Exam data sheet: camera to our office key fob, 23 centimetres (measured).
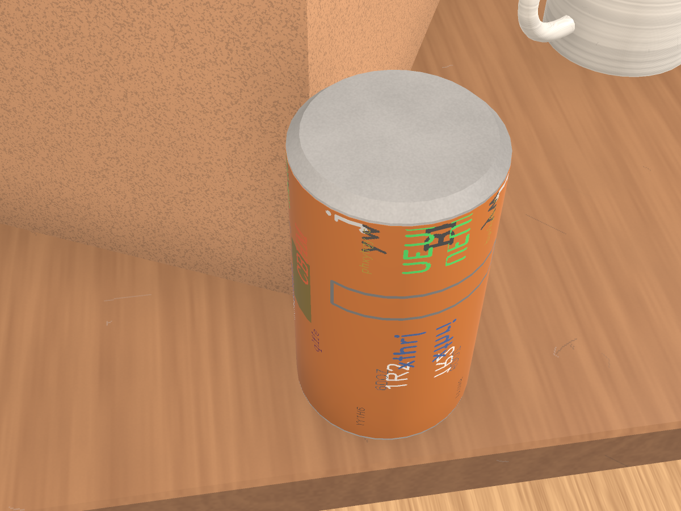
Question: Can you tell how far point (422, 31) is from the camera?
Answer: 48.8 centimetres.

